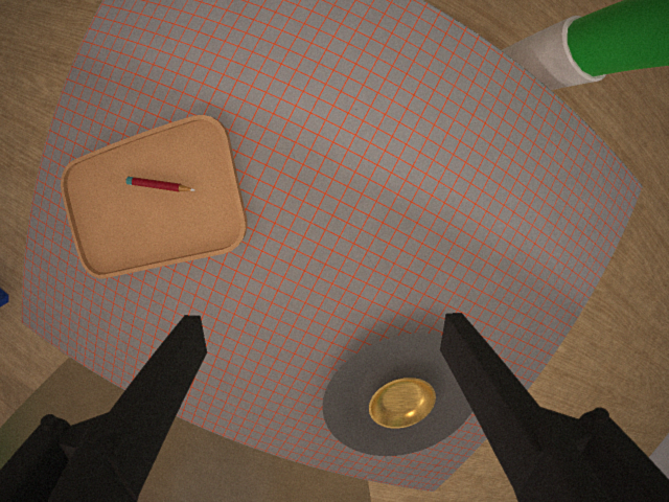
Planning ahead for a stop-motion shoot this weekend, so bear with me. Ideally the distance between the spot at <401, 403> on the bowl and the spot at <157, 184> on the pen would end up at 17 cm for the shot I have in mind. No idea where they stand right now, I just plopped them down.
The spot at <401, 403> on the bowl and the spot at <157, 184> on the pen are 40.7 cm apart.
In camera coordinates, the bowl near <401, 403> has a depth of 42.6 cm.
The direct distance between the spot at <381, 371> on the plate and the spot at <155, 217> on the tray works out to 33.1 cm.
